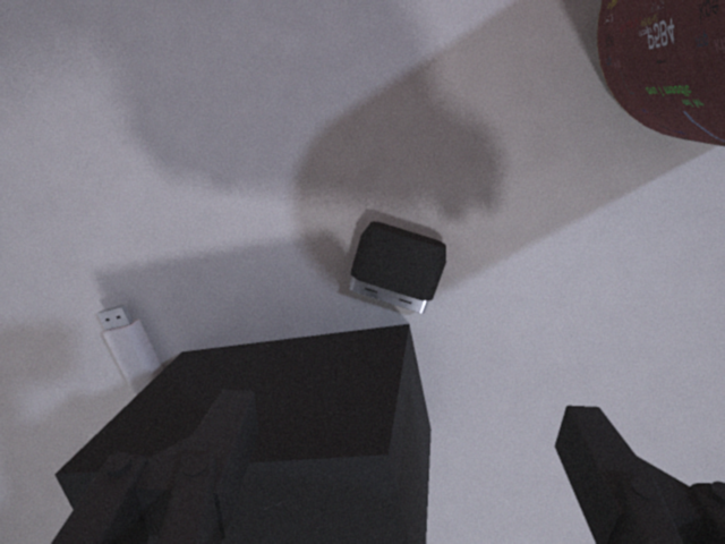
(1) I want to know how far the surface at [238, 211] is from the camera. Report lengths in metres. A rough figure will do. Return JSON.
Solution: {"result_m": 0.19}
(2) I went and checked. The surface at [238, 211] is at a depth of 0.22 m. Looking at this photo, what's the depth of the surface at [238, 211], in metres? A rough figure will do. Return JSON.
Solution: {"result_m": 0.22}
